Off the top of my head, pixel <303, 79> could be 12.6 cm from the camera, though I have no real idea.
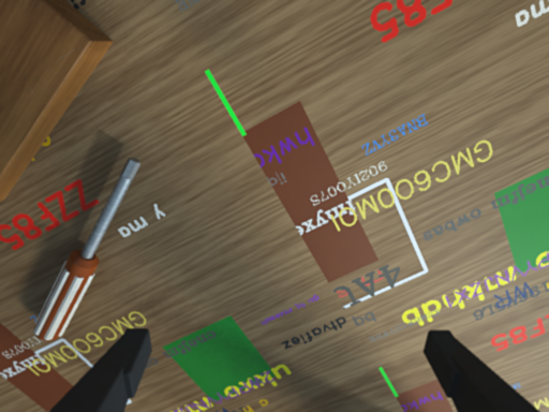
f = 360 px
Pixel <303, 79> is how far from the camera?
17.6 cm.
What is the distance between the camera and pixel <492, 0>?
16.5 cm.
